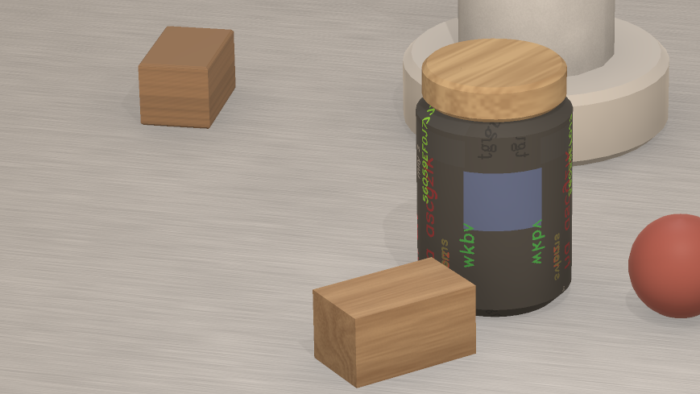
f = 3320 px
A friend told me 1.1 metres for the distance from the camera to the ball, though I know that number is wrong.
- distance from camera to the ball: 1.3 metres
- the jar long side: 0.1 metres
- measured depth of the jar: 1.3 metres
